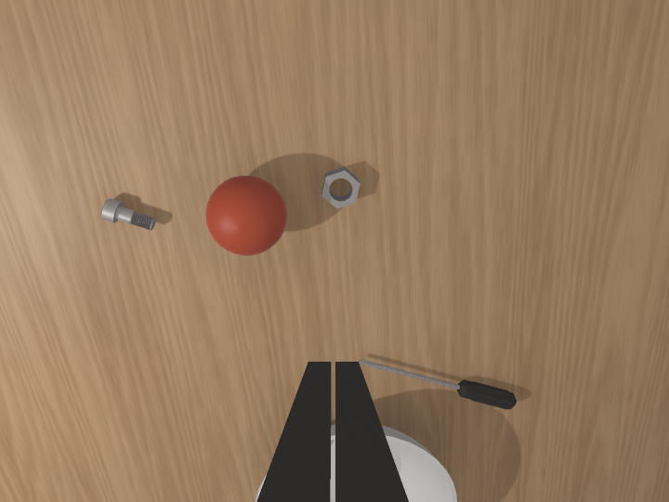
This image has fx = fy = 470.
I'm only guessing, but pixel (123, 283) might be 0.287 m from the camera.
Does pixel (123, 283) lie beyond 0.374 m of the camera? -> no
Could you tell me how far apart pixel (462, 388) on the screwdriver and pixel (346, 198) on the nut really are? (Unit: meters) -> Estimated: 0.152 m.
